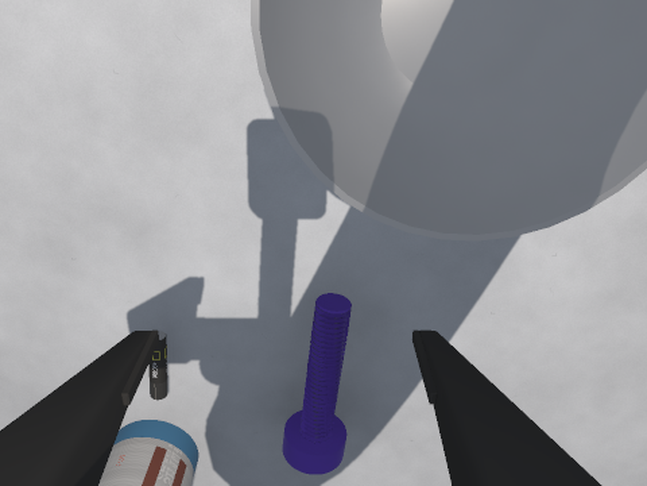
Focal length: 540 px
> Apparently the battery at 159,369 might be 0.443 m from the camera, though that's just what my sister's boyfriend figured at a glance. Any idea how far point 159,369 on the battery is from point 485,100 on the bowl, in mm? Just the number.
233
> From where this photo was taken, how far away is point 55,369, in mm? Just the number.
331
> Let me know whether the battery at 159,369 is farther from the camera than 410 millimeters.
No.
